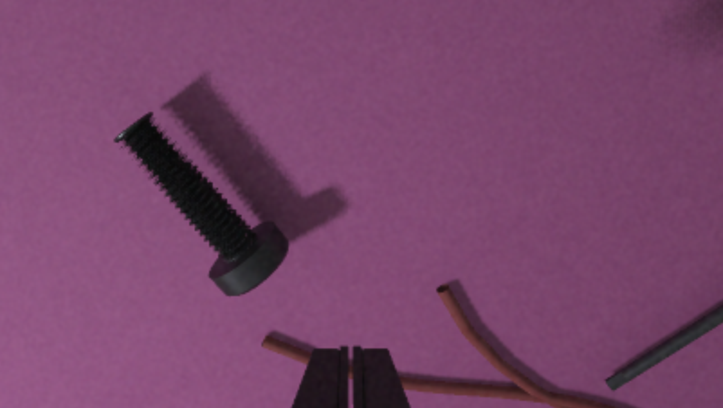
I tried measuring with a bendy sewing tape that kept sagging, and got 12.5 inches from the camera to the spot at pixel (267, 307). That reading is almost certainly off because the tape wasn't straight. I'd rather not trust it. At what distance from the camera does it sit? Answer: 9.9 inches.
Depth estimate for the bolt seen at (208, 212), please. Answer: 7.8 inches.
